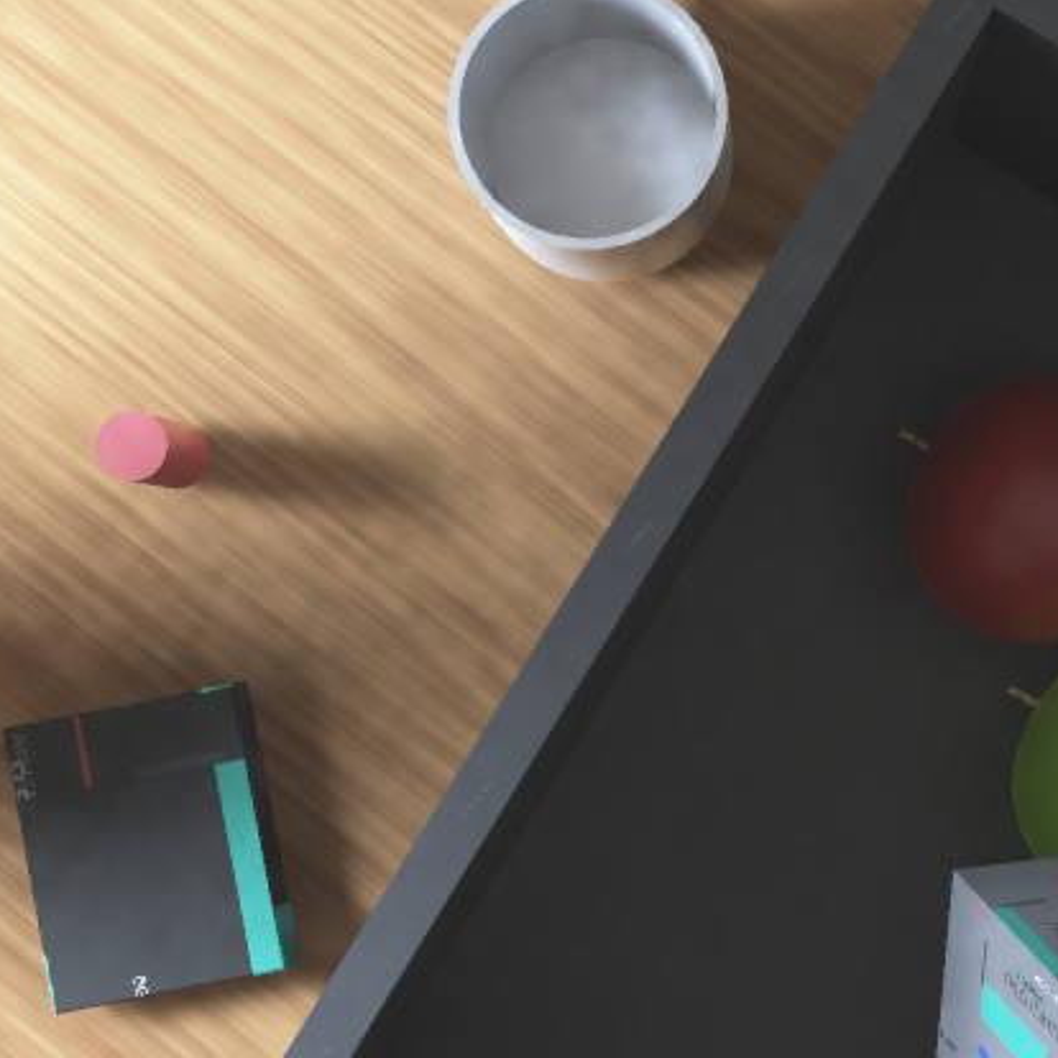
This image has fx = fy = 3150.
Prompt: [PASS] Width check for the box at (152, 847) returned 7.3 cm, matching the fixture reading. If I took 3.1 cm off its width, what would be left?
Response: It works out to 4.2 cm.

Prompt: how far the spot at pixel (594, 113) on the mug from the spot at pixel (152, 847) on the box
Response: It comes to 26 cm.

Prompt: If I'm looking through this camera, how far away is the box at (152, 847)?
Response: The depth is 94.2 cm.

